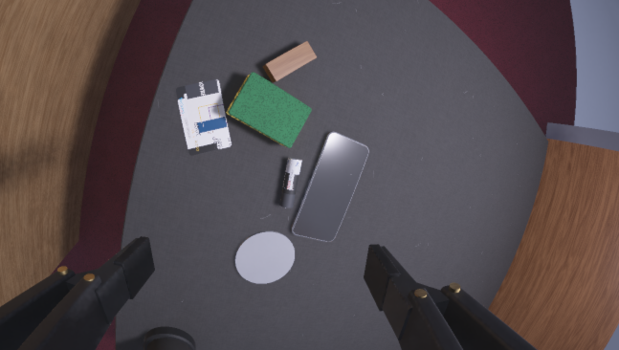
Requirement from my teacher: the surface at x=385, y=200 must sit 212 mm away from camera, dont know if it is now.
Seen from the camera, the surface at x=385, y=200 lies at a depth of 434 mm.
